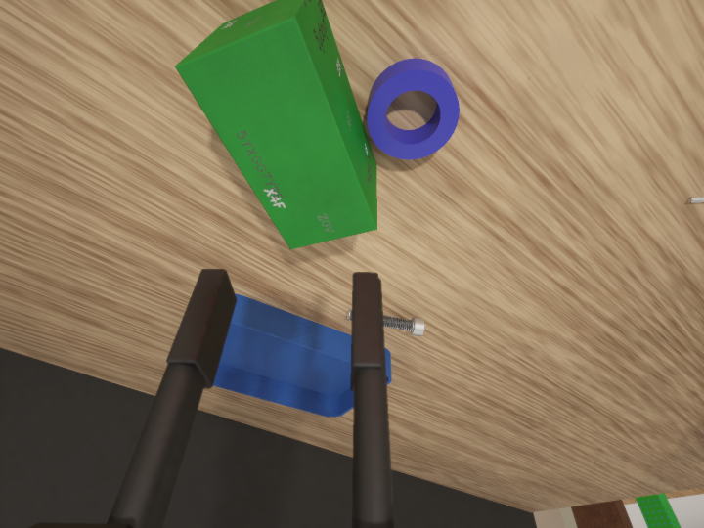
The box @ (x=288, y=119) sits 16.5 cm from the camera.
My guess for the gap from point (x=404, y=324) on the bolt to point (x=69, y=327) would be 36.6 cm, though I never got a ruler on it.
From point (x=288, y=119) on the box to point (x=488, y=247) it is 21 cm.
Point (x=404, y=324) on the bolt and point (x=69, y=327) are 38.4 cm apart.
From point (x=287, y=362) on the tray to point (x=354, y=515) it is 39.6 cm.
